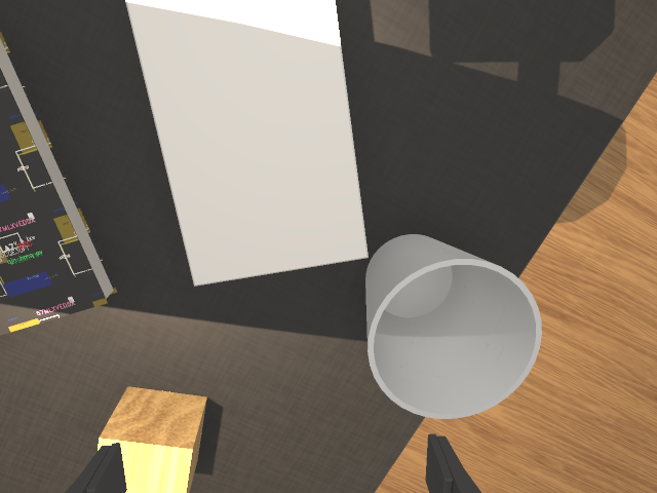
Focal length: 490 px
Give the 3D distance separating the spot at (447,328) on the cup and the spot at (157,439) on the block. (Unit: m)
0.197
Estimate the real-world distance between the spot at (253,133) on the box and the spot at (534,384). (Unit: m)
1.291
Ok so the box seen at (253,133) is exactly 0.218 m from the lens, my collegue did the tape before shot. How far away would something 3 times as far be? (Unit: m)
0.654
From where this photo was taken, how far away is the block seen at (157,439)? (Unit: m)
0.306
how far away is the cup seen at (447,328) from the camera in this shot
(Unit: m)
0.325
